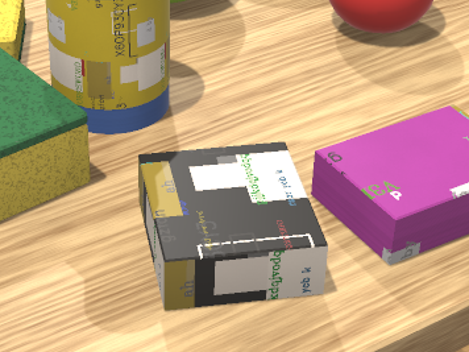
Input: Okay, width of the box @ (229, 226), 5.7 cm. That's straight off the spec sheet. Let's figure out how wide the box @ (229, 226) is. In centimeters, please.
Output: 5.7 cm
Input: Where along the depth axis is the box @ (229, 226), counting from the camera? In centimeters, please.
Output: around 39.8 cm
